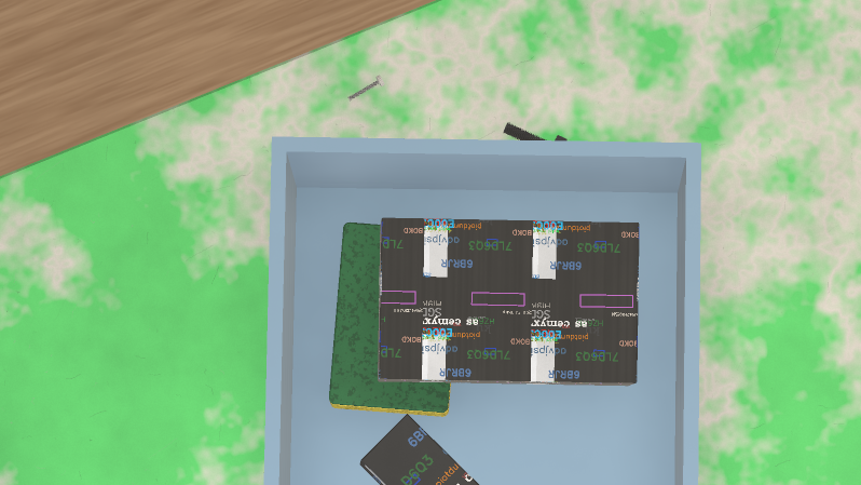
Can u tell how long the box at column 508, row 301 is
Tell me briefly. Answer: close to 16 cm
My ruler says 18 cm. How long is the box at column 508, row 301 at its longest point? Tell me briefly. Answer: 18 cm, as you mentioned.
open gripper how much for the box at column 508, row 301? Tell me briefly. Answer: 11 cm
